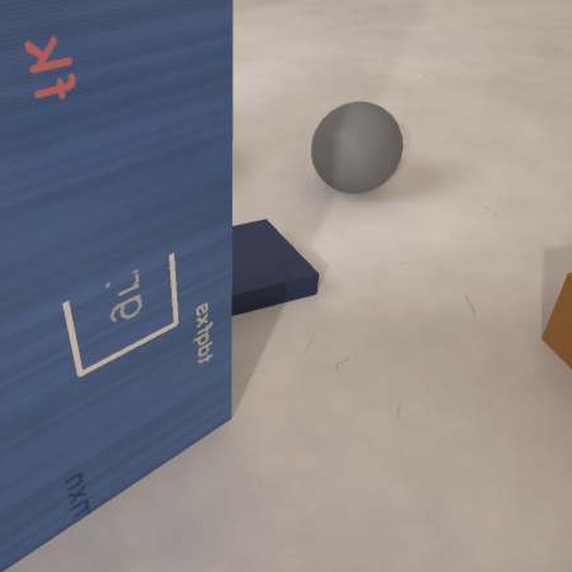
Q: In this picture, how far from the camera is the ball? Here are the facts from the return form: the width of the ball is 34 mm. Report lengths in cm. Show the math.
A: Real size ≈ 3.4 cm (as stated)
Opposite edges: (311, 147), (402, 147)
Apparent size = 402 − 311 = 91 px
Focal length ≈ 600 px
Distance = focal length × real size ÷ apparent size = 600 × 3.4 ÷ 91 = 22.4 cm
